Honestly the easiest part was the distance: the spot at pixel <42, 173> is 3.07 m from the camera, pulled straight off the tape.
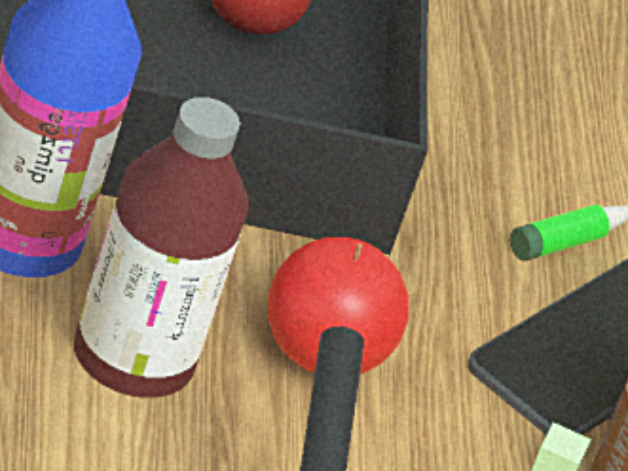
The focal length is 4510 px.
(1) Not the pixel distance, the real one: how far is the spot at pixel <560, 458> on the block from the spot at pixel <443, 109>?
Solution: I get 0.39 m.
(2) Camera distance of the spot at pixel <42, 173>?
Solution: It's 3.07 m, as stated.
